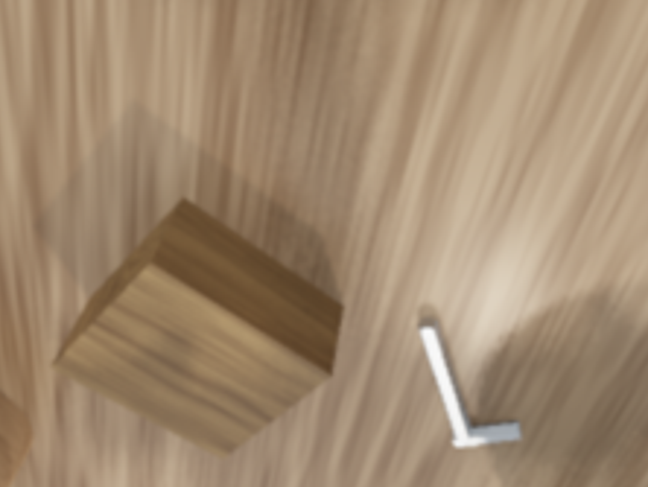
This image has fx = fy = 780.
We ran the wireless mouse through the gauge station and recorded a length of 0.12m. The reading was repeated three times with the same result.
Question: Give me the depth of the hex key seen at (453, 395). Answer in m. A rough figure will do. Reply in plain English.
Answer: Relative to the camera, the hex key seen at (453, 395) sits at a depth of 0.23m.

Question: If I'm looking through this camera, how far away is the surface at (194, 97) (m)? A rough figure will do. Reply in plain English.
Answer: The camera is separated from the surface at (194, 97) by 0.18m.

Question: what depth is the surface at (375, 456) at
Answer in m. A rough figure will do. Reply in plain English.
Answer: Relative to the camera, the surface at (375, 456) sits at a depth of 0.26m.

